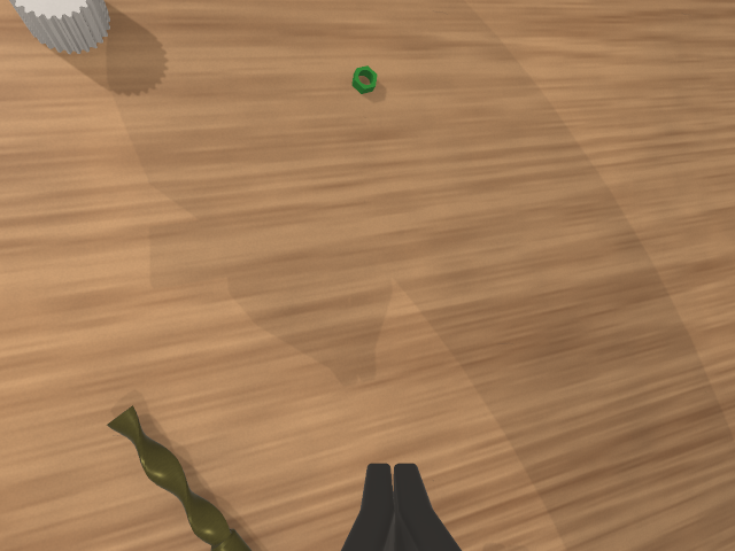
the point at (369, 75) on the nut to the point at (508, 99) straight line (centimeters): 7.2
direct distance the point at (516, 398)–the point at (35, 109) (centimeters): 22.5
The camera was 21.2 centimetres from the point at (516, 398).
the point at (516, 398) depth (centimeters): 21.2
